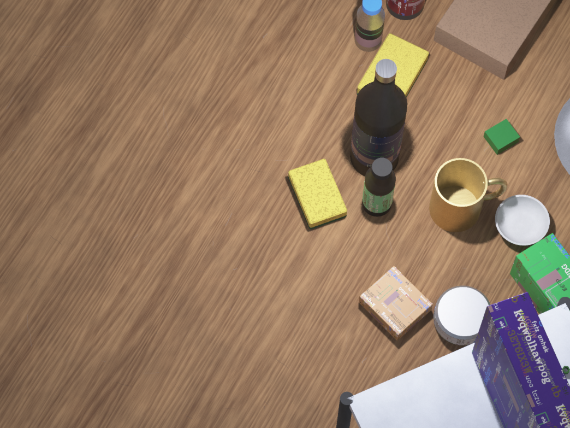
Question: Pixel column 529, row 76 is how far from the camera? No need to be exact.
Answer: Roughly 3 m.

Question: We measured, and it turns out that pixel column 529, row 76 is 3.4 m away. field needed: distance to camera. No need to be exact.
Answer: 3.4 m.

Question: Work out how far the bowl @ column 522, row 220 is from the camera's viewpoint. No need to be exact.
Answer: Depth: 3.3 m.

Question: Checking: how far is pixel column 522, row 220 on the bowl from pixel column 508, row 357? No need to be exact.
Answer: Straight line: 0.7 m.

